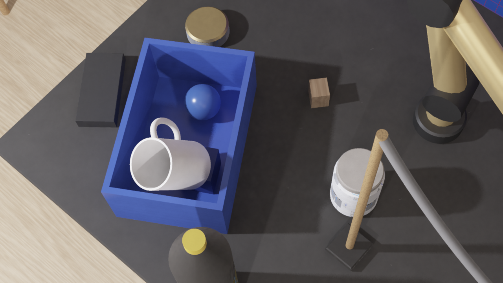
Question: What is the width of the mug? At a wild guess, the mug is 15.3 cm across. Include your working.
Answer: Depth ≈ 115.4 cm
Opposite edges: (139, 142), (200, 185)
Size in the image = √((200 − 139)² + (185 − 142)²) = 75 px
Focal length ≈ 710 px
Real size = depth × size in the image ÷ focal length = 115.4 × 75 ÷ 710 = 12.2 cm
